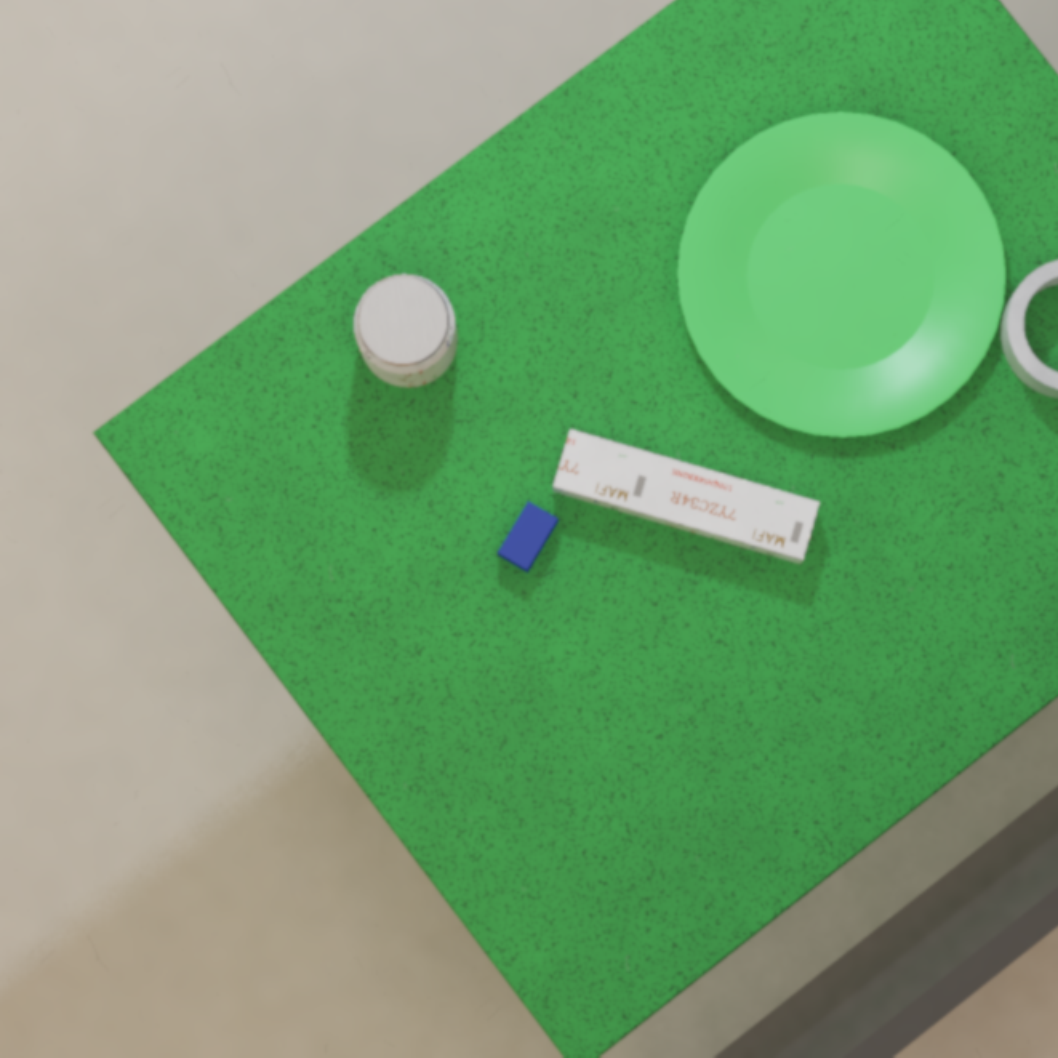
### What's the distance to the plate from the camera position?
approx. 3.06 m

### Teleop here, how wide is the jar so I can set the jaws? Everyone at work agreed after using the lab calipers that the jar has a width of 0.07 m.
0.07 m

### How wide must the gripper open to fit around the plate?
approx. 0.24 m

